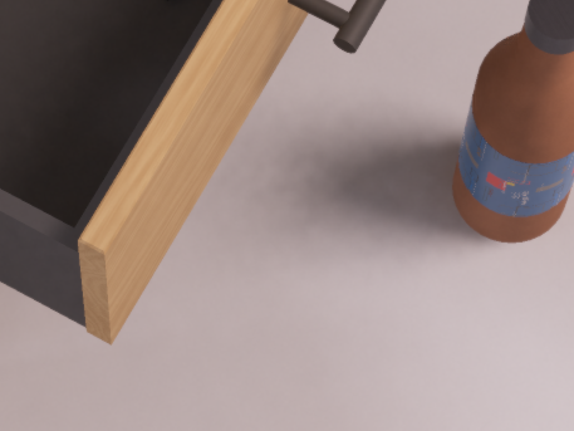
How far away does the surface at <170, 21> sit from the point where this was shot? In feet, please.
I'd estimate 4.4 ft.
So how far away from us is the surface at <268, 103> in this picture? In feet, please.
5.3 ft from the camera.
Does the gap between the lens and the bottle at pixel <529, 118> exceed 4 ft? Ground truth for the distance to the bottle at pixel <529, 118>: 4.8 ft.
yes
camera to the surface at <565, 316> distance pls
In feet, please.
It's 5.2 ft away.
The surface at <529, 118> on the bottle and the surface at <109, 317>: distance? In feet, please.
It comes to 0.9 ft.
